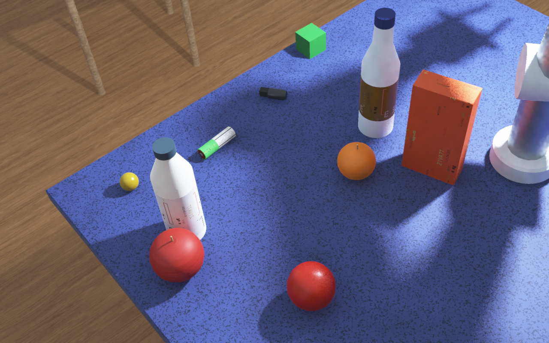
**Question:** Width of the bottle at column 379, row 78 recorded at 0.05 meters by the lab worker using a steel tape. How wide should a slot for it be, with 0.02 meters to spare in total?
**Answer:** 0.07 meters

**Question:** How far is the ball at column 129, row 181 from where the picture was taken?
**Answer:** around 0.883 meters

